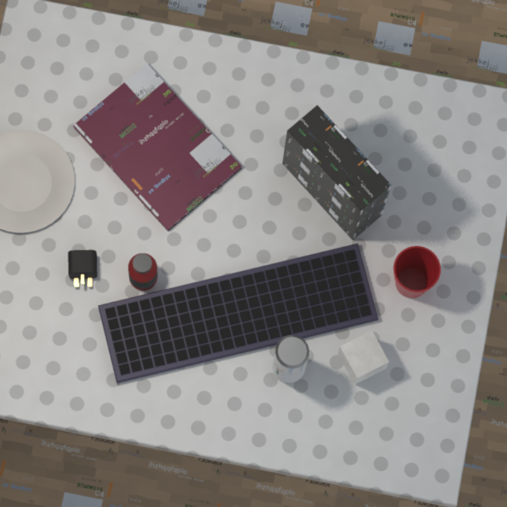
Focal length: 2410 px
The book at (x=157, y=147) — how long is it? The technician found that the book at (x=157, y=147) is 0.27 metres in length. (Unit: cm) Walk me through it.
Physical size ≈ 27.0 cm (as stated)
There's nothing to calculate: the length is 27.0 cm.
